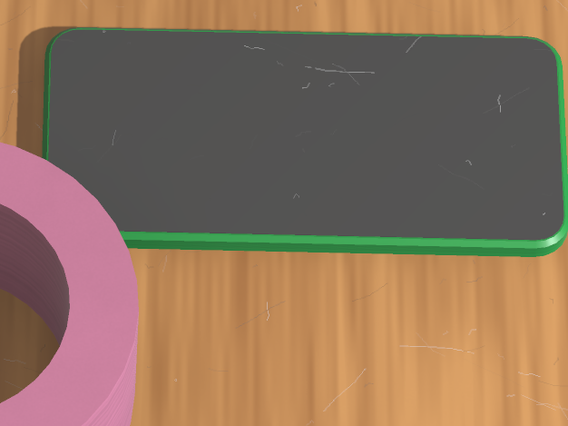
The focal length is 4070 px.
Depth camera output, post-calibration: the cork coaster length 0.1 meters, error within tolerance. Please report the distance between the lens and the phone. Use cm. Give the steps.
Physical size: about 16.0 cm
Edges: (43, 136), (565, 147)
Size in the image = sqrt((565 - 43)^2 + (147 - 136)^2) = 522 px
Distance = focal length * physical size / size in the image = 4070 * 16.0 / 522 = 124.8 cm
